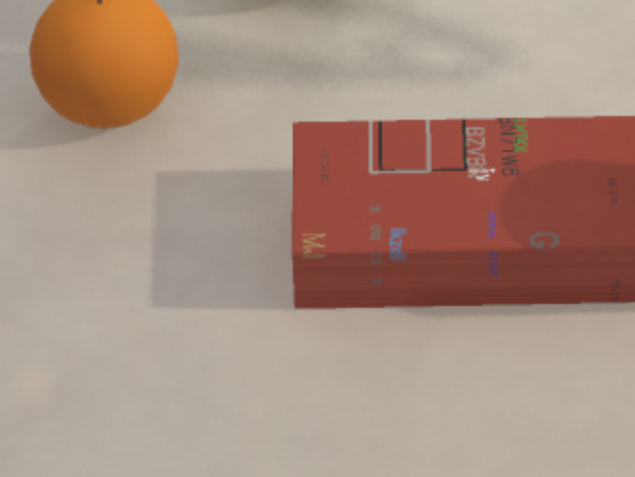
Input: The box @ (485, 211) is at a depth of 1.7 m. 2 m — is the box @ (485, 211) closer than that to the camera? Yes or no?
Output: Yes.
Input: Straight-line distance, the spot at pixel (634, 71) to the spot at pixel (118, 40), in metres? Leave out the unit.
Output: 0.2
